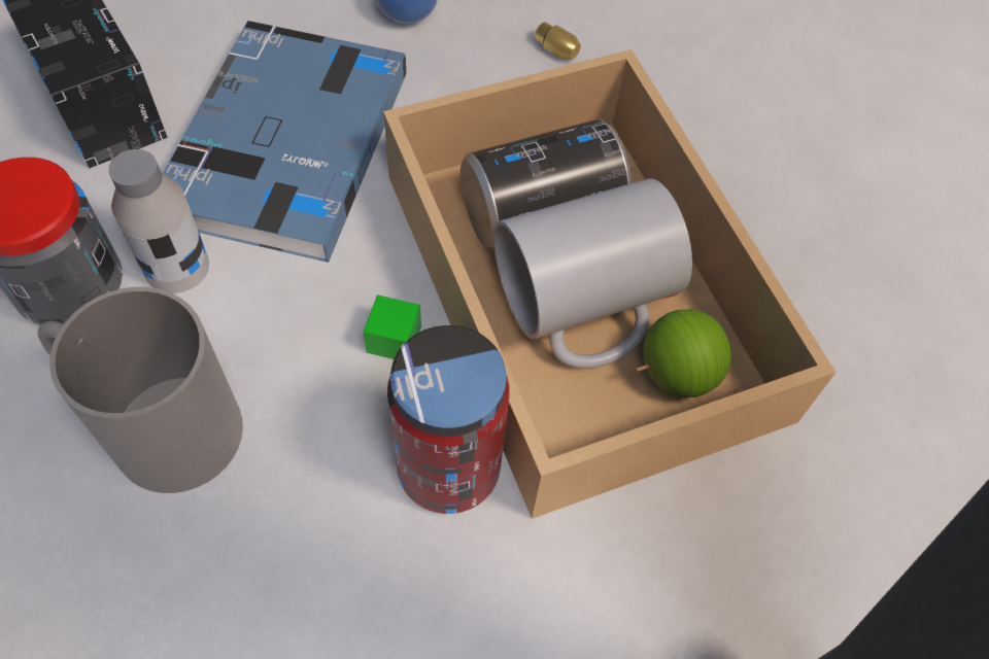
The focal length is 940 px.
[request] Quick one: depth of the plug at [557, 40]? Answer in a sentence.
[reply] The plug at [557, 40] sits about 805 millimeters away.
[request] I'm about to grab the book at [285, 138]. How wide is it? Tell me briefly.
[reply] Around 146 millimeters across.
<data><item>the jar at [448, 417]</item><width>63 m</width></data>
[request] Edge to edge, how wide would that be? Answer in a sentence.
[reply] About 63 millimeters, going by the photo. Is 63 m a typo?
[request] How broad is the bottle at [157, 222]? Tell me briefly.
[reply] Around 46 millimeters across.
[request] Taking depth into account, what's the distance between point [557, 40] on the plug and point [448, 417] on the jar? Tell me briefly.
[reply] Around 435 millimeters, point to point.
